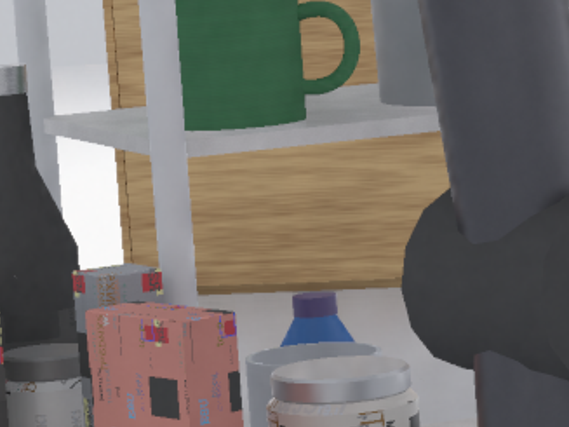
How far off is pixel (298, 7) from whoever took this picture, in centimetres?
194 cm
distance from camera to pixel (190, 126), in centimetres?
192 cm
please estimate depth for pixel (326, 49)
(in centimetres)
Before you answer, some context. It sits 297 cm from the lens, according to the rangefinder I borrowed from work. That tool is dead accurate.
297 cm
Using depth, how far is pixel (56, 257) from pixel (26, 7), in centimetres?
23 cm
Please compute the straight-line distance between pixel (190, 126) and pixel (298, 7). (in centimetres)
10 cm
